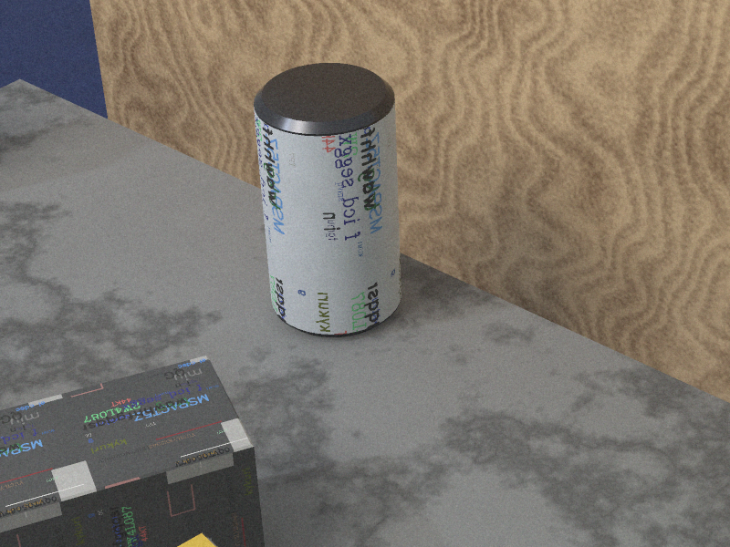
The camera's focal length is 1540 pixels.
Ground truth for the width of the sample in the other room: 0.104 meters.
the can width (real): 0.064 meters
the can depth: 0.713 meters
